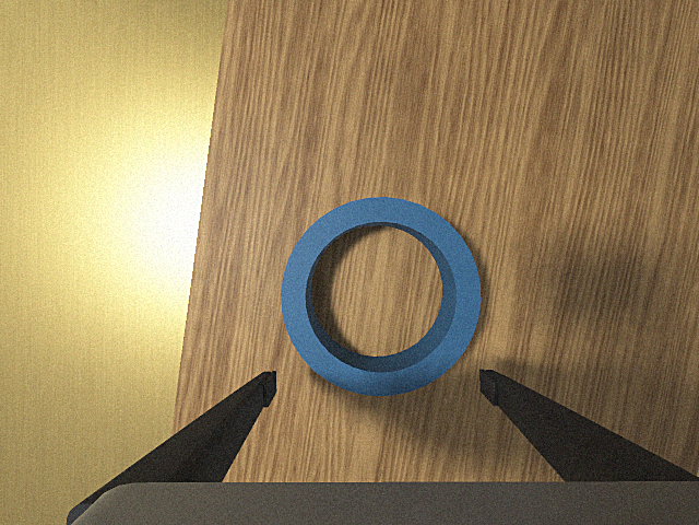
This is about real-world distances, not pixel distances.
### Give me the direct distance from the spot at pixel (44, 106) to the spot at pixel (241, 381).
~0.192 m

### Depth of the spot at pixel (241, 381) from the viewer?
~0.184 m

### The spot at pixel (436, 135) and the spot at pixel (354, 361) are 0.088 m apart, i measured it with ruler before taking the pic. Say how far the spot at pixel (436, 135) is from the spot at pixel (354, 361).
0.088 m

